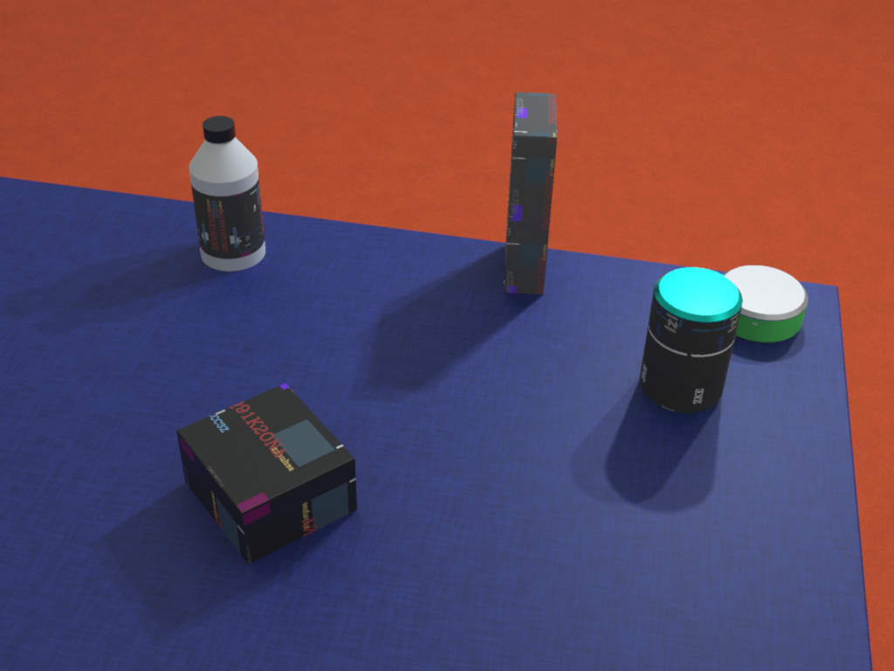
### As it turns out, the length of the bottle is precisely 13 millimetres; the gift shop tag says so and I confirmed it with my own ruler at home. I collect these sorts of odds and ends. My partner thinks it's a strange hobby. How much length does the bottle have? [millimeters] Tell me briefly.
It looks closer to 155 millimetres, so I'd double-check that 13 millimetres.

